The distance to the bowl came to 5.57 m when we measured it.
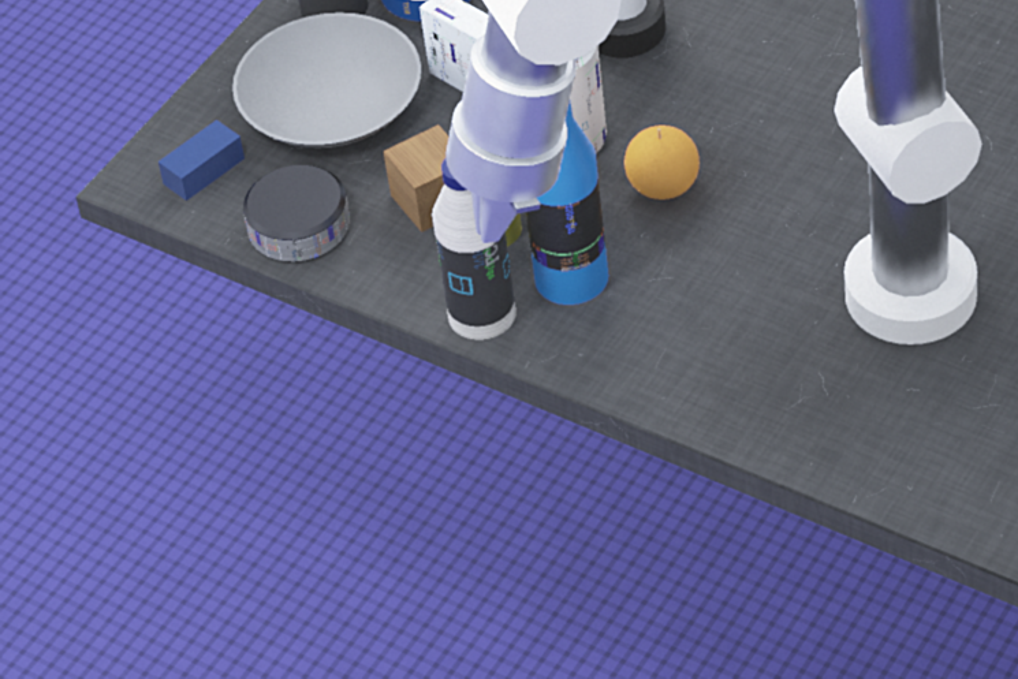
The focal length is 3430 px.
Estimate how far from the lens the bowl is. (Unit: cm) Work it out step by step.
Distance = 557.0 cm (your figure)
There's nothing to calculate: the depth is 557.0 cm.
